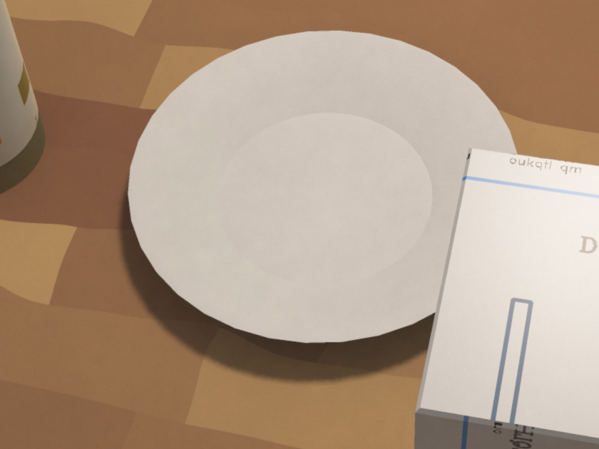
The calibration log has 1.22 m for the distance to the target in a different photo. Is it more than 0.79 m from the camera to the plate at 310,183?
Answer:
no
